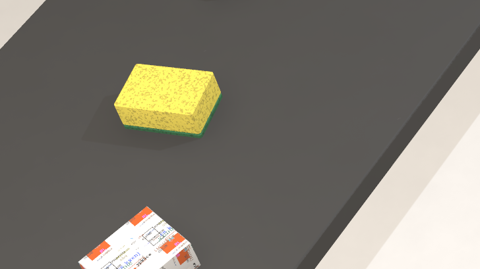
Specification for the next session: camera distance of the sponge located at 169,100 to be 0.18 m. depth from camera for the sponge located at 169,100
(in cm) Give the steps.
Real size ≈ 7.3 cm
Endpoints: (164, 133), (172, 67)
Apparent size = √((172 - 164)² + (133 - 67)²) = 66 px
Focal length ≈ 1780 px
Distance = focal length · real size / apparent size = 1780 · 7.3 / 66 = 196.9 cm
